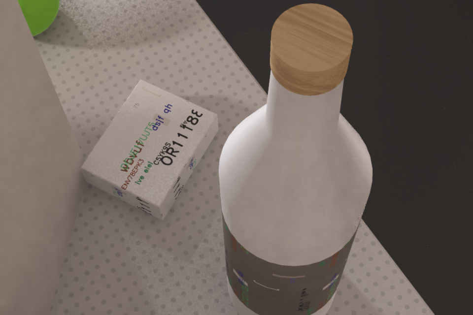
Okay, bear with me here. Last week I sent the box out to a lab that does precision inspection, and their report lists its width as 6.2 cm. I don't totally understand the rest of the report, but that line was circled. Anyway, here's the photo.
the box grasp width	6.2 cm.
